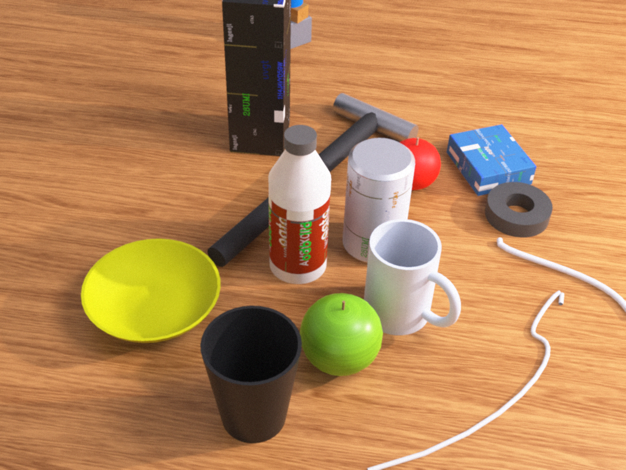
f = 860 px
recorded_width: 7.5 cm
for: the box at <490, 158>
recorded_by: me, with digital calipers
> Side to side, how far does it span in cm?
7.5 cm
